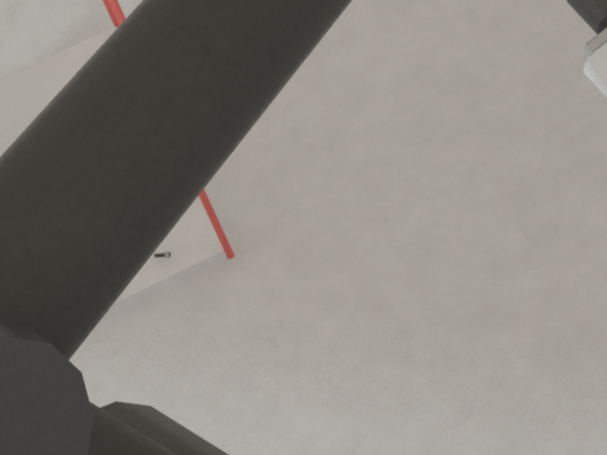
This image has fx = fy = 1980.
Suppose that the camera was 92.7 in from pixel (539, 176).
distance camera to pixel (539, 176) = 92.7 in
